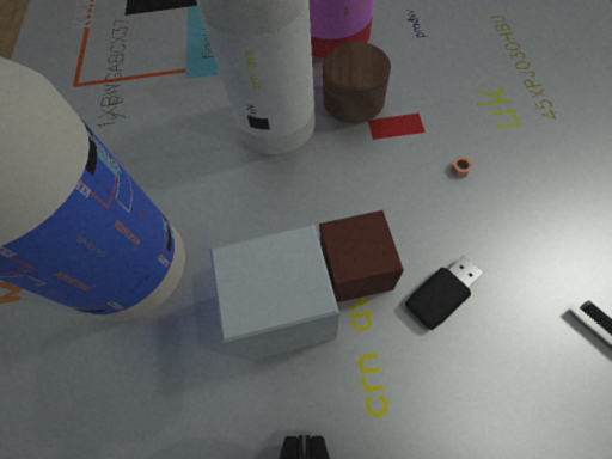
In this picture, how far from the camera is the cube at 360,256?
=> Its depth is about 16 cm.
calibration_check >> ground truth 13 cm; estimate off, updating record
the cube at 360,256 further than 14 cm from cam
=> No.
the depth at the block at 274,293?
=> 11 cm from the camera.
